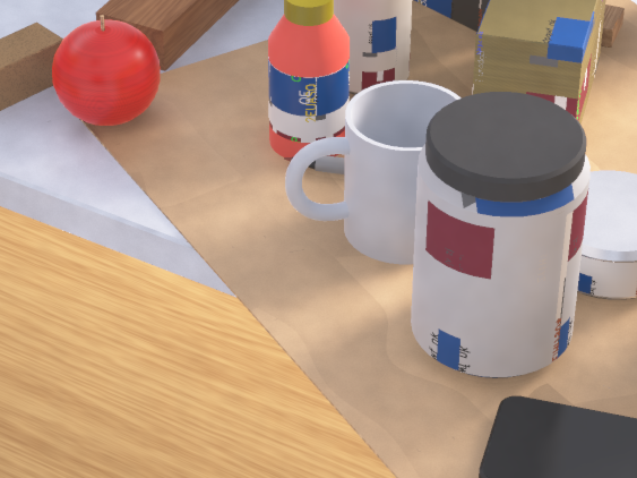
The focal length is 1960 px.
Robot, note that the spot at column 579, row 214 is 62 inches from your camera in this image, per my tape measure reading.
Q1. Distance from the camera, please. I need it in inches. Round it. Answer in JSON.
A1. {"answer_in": 62}

